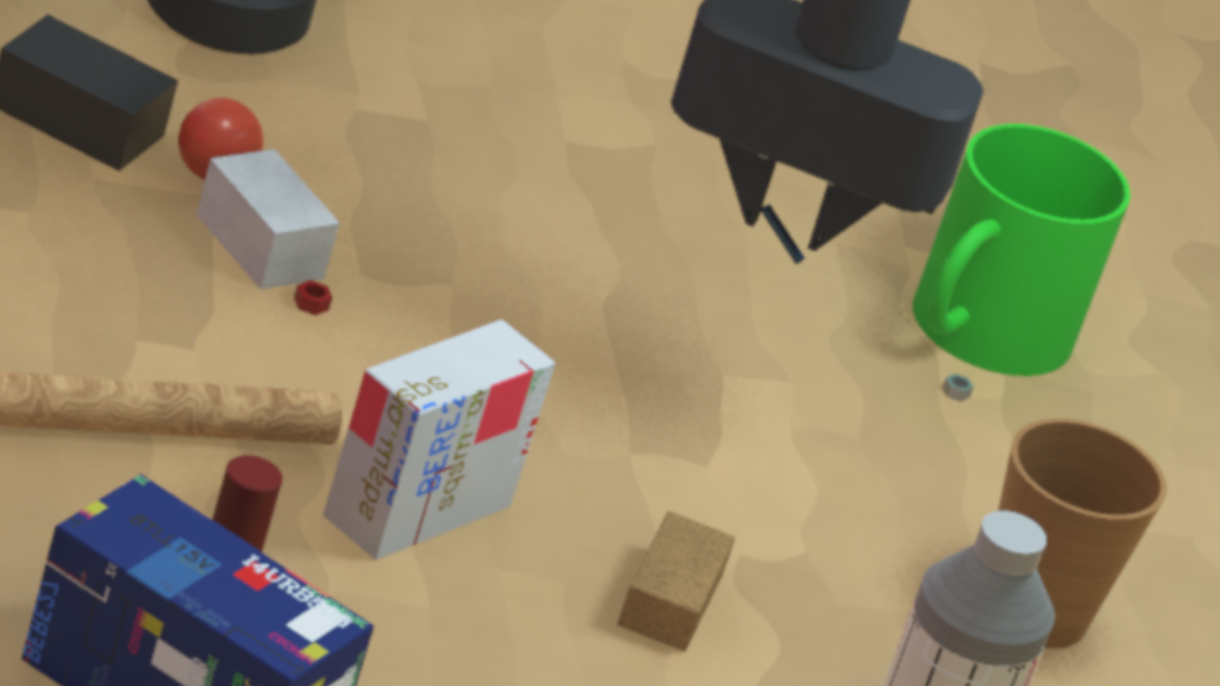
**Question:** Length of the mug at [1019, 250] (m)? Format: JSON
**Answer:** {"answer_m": 0.13}

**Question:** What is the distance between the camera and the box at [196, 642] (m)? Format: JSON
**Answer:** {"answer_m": 2.41}

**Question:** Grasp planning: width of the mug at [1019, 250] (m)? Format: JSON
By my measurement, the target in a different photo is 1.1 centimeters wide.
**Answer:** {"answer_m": 0.08}

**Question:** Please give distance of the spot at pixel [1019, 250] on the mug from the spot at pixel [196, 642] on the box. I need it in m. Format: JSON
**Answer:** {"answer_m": 0.59}

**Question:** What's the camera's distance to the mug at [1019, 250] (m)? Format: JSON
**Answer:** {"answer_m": 2.81}

